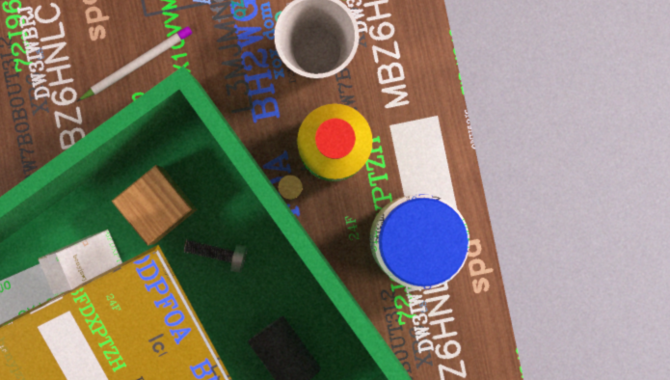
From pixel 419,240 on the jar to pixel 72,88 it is 13 inches.
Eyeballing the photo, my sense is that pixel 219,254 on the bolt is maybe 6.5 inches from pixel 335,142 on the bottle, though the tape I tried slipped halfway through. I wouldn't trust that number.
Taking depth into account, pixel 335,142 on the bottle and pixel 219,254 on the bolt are 6.4 inches apart.
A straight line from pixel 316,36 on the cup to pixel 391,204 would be 7 inches long.
